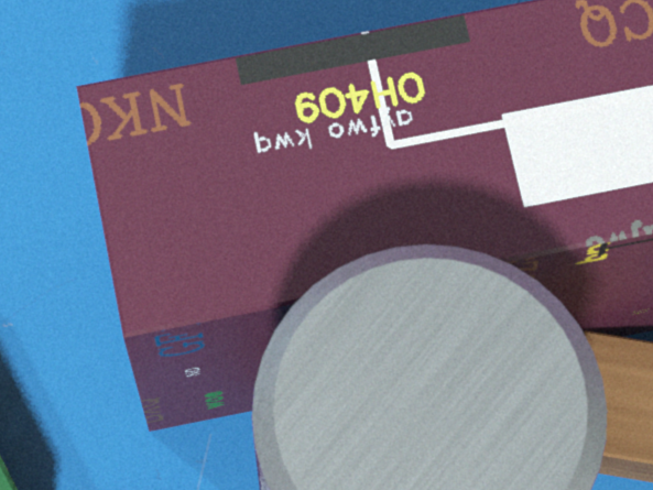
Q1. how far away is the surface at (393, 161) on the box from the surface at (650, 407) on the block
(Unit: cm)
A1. A string stretched from the surface at (650, 407) on the block to the surface at (393, 161) on the box would measure 9.3 centimeters.

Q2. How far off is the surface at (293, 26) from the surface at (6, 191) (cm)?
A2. A string stretched from the surface at (6, 191) to the surface at (293, 26) would measure 8.1 centimeters.

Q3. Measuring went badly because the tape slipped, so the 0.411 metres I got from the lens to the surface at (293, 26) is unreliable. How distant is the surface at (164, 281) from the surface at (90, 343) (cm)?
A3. Measured in 3D, the distance from the surface at (90, 343) to the surface at (164, 281) is 8.2 centimeters.

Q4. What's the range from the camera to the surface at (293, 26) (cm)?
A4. Seen from the camera, the surface at (293, 26) lies at a depth of 63 centimeters.

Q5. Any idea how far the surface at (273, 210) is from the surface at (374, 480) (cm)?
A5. Going straight from the surface at (273, 210) to the surface at (374, 480) covers 8.2 centimeters.

